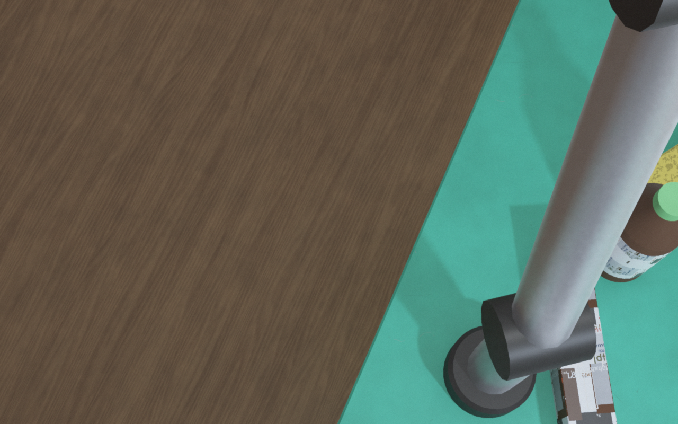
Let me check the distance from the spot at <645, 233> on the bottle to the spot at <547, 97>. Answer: The distance is about 220 millimeters.
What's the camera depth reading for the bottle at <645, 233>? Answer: That's 885 millimeters.
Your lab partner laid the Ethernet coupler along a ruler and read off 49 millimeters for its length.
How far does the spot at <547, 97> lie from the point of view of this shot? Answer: It's about 1052 millimeters away.
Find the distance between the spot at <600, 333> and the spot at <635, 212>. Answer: Estimated: 122 millimeters.
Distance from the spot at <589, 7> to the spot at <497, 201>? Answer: Around 241 millimeters.
